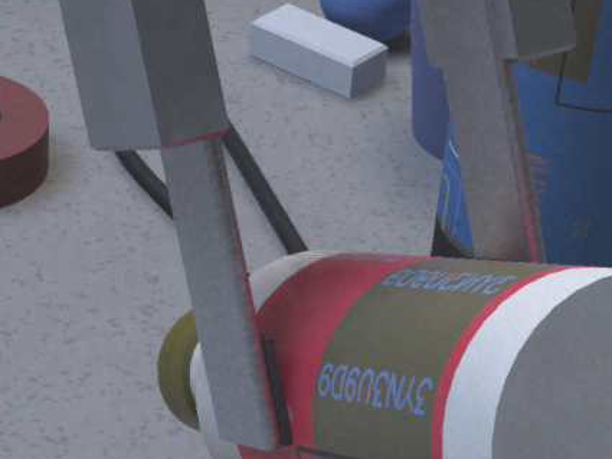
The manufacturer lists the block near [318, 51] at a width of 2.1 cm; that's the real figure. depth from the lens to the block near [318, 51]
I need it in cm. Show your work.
Real size ≈ 2.1 cm (given)
Edge pixels: (305, 79), (329, 22)
Apparent size = √((329 - 305)² + (79 - 22)²) = 62 px
Focal length ≈ 2230 px
Depth = focal length × real size / apparent size = 2230 × 2.1 / 62 = 75.5 cm
